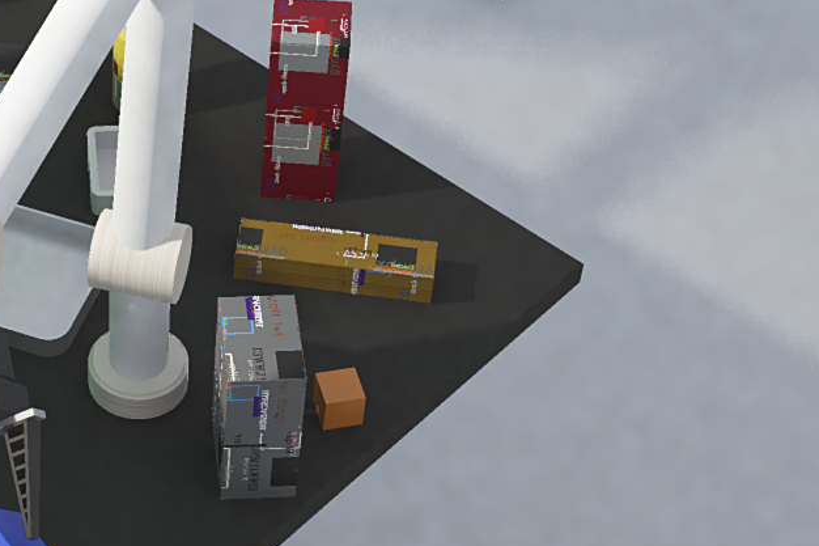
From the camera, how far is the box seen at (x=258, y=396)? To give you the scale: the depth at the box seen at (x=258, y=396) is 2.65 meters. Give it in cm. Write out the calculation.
Distance from the camera ≈ 265.0 cm (your figure)
Answer: 265.0 cm
